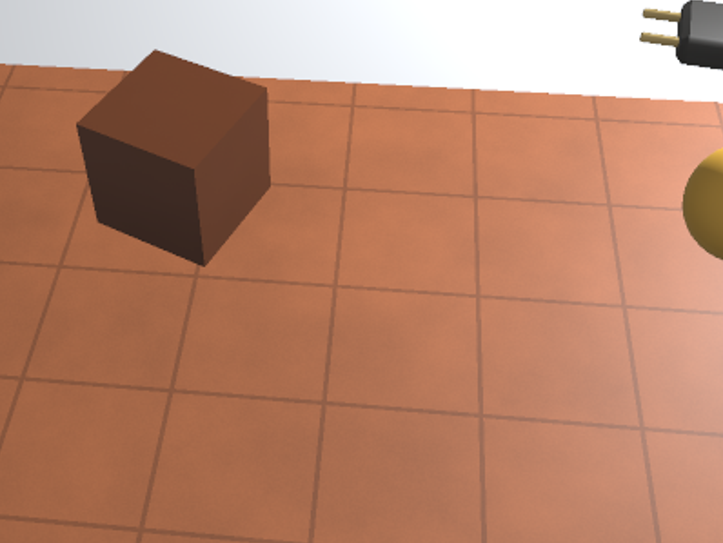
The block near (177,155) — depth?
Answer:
332 millimeters.
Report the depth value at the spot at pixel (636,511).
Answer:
307 millimeters.
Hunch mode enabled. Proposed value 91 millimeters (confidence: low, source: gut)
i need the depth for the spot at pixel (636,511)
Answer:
307 millimeters.
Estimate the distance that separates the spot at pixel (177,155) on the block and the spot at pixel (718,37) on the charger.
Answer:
250 millimeters.
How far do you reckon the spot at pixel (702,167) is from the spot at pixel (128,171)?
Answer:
199 millimeters.
